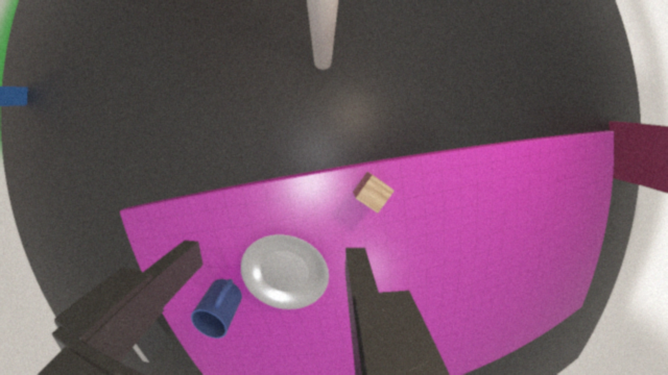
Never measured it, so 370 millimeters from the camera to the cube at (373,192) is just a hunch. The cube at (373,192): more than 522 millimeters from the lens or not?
No
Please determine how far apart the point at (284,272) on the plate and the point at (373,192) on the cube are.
Roughly 209 millimeters
